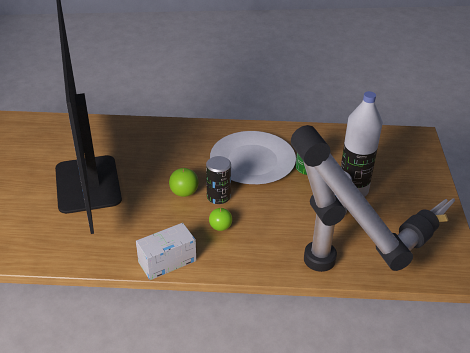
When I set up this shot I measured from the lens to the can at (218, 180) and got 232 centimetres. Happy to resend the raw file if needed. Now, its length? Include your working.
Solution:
Depth = 232.0 cm (as stated)
Edge pixels: (218, 156), (218, 204)
Size in the image = 204 - 156 = 48 px
Focal length ≈ 630 px
True size = depth · size in the image / focal length = 232.0 · 48 / 630 = 17.7 cm
